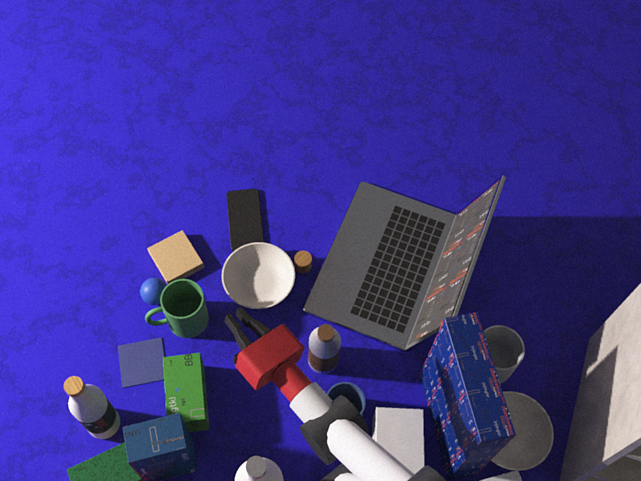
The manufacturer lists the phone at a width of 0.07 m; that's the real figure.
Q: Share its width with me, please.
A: 0.07 m
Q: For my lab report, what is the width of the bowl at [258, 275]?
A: 0.15 m wide.
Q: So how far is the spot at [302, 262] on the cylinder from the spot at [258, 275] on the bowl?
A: It comes to 0.1 m.
